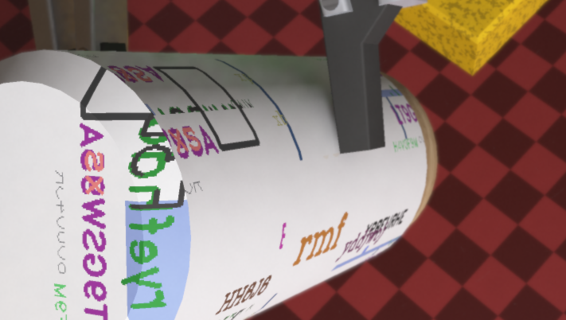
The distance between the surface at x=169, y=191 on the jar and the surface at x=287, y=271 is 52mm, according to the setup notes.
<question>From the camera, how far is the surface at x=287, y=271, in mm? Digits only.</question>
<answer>201</answer>
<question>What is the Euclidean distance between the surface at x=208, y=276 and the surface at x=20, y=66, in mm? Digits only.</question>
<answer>55</answer>
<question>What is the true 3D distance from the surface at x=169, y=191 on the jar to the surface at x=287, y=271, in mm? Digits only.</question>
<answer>52</answer>
